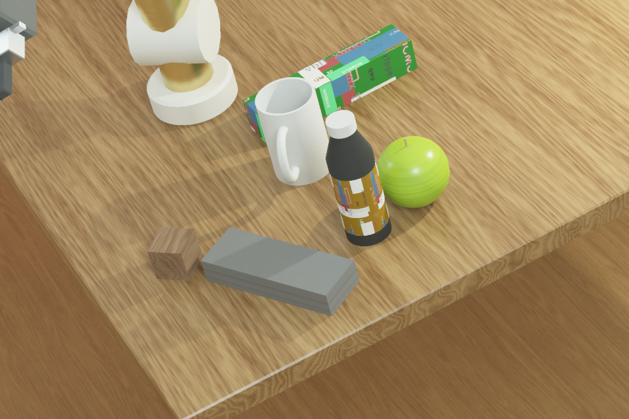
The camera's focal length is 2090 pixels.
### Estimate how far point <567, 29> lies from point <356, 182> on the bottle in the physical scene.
1.3 feet

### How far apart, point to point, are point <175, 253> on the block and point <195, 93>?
0.9 feet

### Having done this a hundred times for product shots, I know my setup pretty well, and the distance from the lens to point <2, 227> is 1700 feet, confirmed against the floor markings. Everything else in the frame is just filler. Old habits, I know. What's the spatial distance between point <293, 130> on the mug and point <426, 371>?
3.3 feet

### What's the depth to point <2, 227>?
It looks closer to 12 feet, so I'd double-check that 1700 feet.

